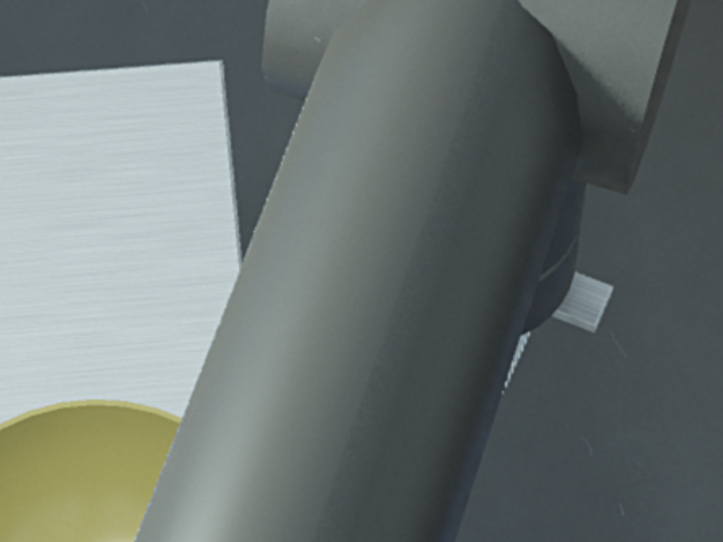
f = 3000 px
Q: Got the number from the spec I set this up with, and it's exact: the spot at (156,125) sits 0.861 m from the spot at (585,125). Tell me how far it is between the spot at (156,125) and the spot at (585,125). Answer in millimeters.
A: 861 millimetres.
